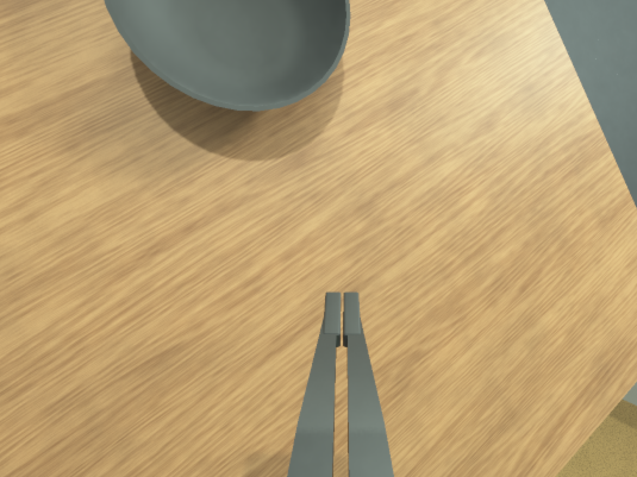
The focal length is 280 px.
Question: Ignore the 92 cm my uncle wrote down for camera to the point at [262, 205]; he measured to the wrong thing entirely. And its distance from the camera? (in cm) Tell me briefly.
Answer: I'd estimate 21.9 cm.

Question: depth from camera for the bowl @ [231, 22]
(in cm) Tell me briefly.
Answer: The camera is 20.9 cm from the bowl @ [231, 22].

